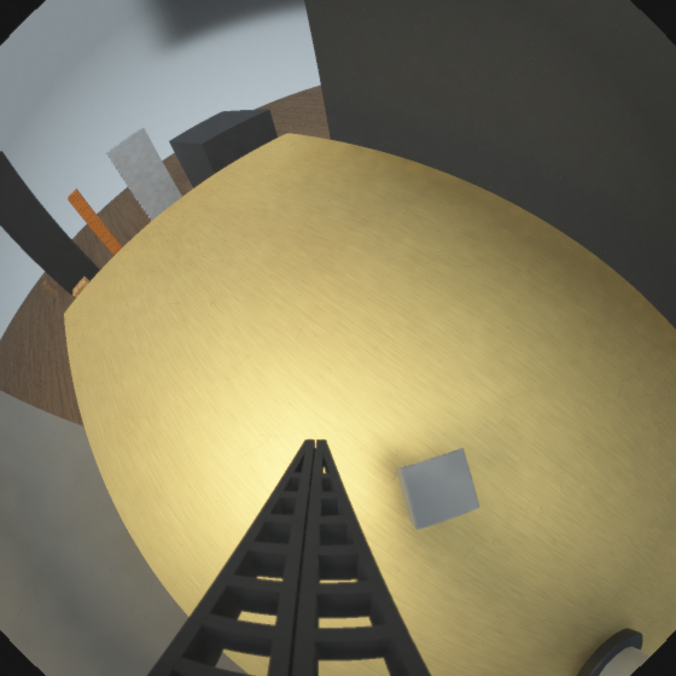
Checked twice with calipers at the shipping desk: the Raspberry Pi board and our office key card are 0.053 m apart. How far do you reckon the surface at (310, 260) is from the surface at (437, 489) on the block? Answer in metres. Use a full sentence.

The direct distance between the surface at (437, 489) on the block and the surface at (310, 260) works out to 0.251 m.

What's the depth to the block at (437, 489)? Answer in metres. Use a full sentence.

Along the camera's viewing axis, the block at (437, 489) is 0.143 m out.

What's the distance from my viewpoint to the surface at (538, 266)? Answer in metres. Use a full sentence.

The camera sees the surface at (538, 266) at a depth of 0.257 m.

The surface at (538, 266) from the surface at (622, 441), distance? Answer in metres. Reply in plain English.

Straight-line distance, the surface at (538, 266) to the surface at (622, 441): 0.215 m.

